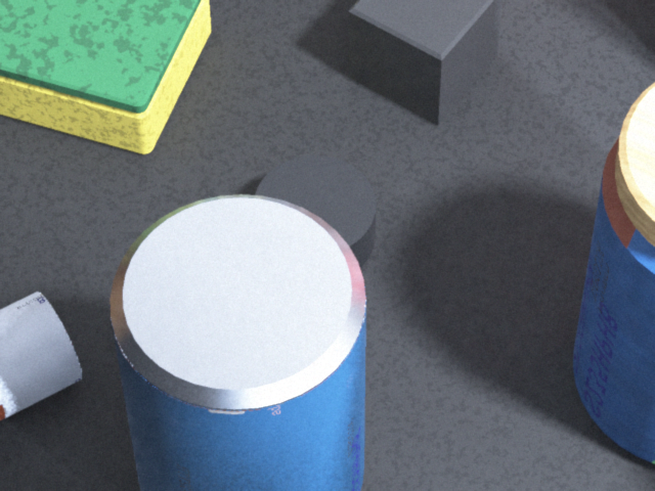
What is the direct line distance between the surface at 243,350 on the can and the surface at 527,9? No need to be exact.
26 centimeters

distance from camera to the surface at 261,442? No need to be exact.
62 centimeters

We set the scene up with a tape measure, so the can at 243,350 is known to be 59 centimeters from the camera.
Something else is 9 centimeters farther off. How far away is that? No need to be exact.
68 centimeters

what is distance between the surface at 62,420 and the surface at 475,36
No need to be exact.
20 centimeters

